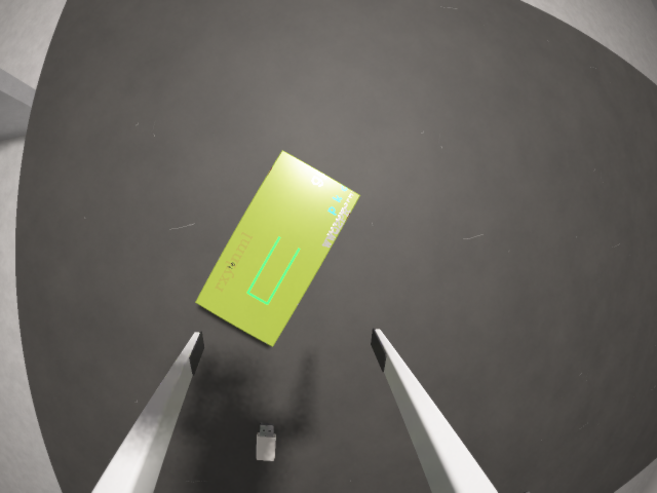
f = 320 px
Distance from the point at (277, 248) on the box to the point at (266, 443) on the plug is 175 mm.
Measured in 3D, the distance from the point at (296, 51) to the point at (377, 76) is 76 mm.
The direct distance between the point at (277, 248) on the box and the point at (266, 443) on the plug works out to 175 mm.
